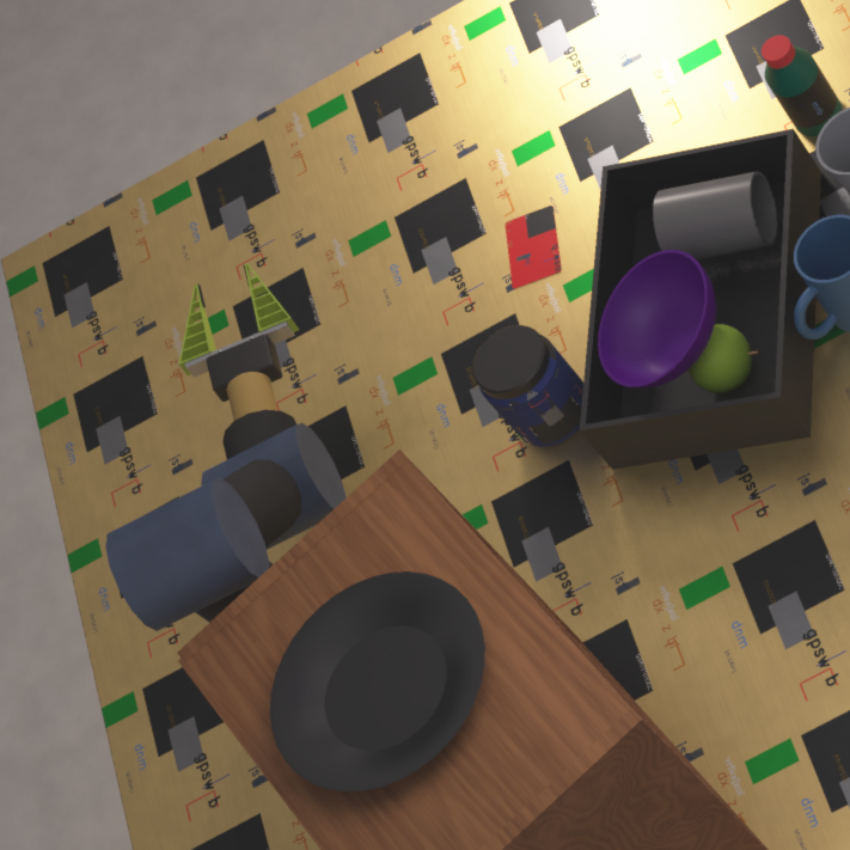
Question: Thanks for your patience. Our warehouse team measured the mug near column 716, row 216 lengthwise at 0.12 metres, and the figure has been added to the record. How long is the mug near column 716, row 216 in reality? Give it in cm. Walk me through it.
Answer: Actual size = 12.0 cm (given)
So the length is 12.0 cm.
